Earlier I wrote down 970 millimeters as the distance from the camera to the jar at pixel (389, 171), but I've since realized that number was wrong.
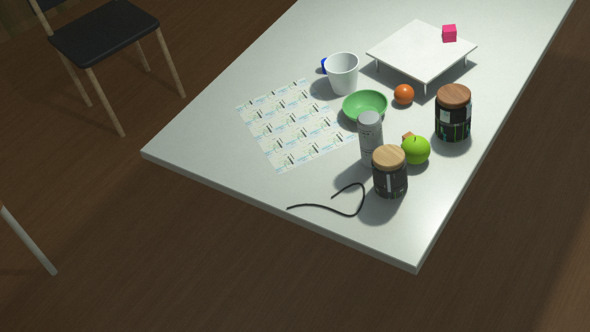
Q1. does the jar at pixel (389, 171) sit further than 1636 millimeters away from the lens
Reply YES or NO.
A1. NO

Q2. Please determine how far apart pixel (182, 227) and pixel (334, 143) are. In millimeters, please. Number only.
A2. 1244

